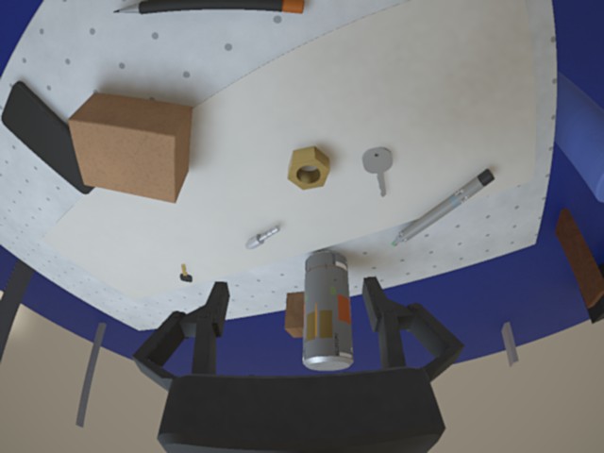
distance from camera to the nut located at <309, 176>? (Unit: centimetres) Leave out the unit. 26.3
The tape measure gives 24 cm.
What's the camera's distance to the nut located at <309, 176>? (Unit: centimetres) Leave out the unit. 24
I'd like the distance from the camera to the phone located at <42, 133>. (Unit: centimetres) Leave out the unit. 19.4
